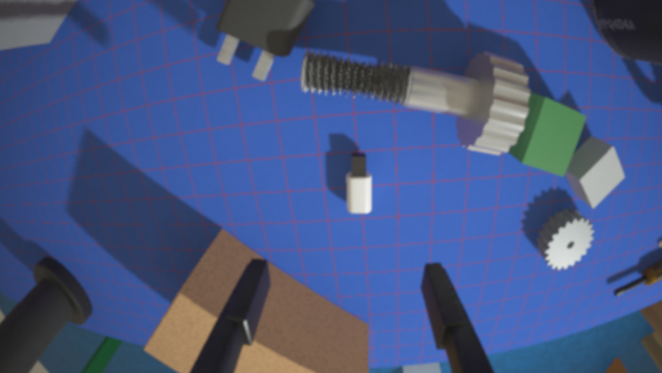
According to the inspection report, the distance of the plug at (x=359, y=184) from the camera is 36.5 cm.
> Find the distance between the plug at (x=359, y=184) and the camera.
The z-distance from the camera to the plug at (x=359, y=184) is 36.5 cm.
